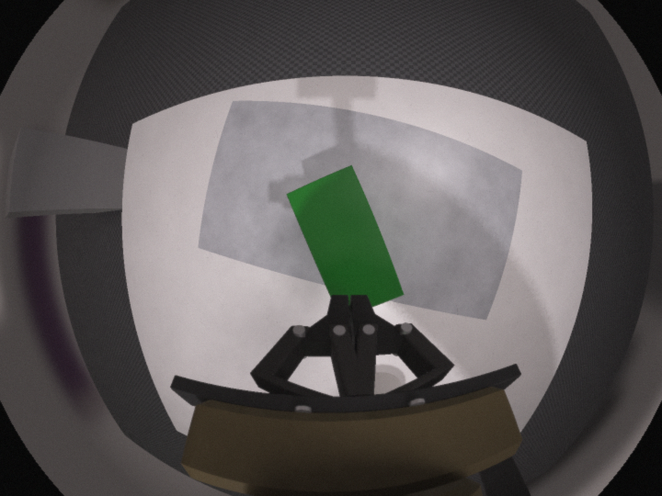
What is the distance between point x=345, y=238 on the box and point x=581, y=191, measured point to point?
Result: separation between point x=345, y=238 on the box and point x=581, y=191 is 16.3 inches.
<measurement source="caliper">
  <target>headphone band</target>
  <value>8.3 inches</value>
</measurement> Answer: 16.3 inches
